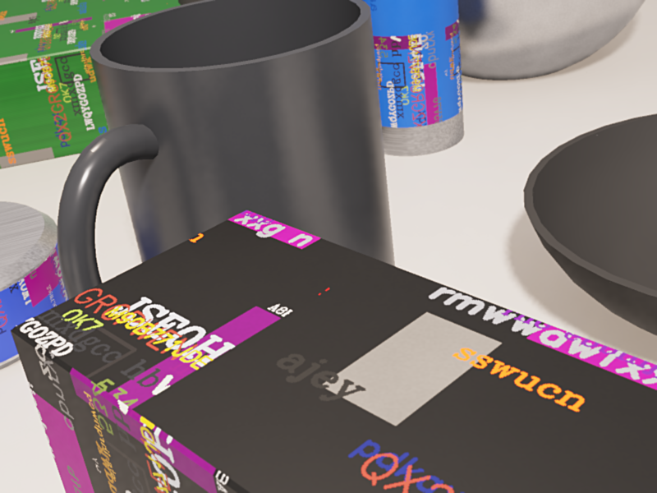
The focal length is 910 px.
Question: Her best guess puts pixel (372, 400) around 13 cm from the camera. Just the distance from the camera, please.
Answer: Roughly 15.1 cm.

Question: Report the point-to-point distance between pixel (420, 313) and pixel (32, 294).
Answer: Roughly 18.7 cm.

